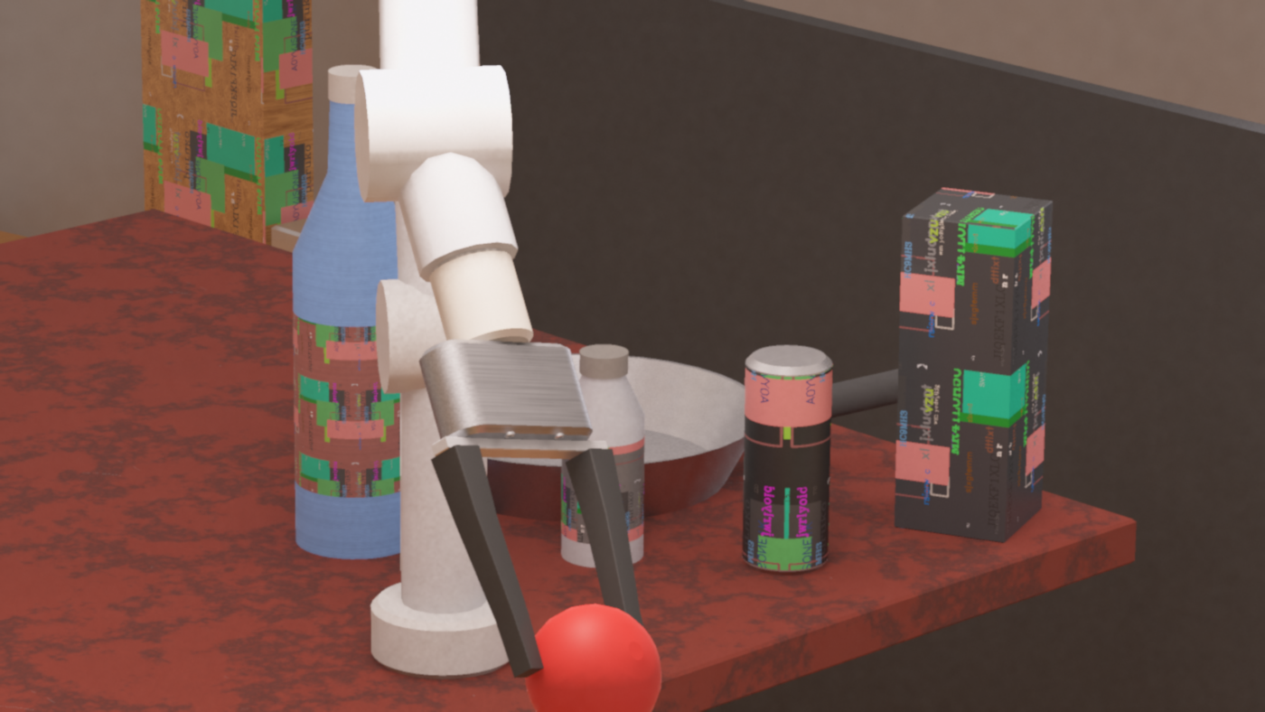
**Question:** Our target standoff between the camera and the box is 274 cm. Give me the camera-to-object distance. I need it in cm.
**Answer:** 303 cm

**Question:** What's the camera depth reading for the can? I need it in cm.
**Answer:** 297 cm

